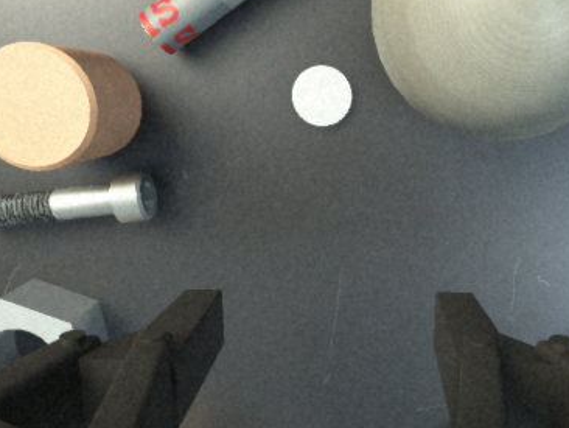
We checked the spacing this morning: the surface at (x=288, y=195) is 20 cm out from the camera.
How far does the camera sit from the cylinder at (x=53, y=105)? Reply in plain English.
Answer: That's 16.7 cm.
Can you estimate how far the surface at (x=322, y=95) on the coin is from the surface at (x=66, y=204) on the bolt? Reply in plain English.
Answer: It comes to 8.4 cm.
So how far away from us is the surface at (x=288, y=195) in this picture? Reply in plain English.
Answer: 20 cm.
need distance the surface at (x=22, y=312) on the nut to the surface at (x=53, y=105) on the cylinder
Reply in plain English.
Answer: I get 6.7 cm.
